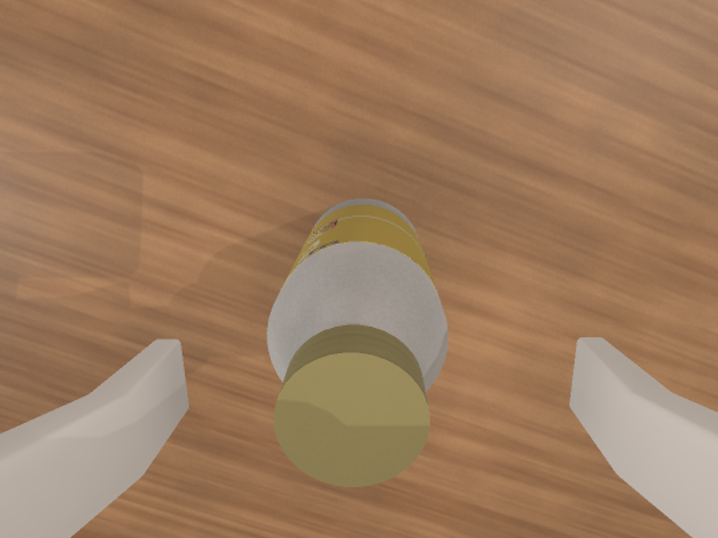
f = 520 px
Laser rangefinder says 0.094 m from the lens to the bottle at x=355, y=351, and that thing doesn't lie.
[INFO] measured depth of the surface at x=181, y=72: 0.196 m
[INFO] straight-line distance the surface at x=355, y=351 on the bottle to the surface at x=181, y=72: 0.15 m
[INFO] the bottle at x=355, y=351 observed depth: 0.094 m
